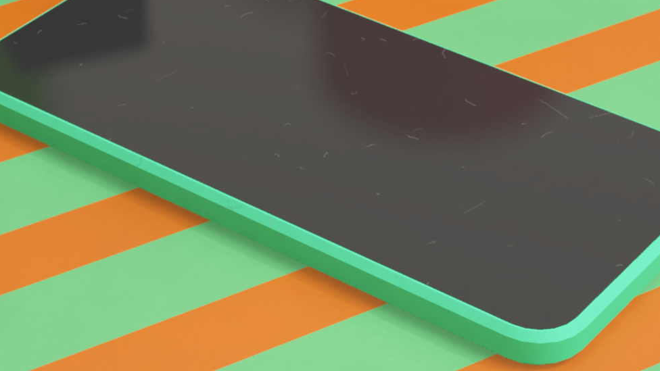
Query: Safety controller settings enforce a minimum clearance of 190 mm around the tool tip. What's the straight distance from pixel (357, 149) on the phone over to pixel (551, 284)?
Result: 57 mm
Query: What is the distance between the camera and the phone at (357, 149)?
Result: 429 mm
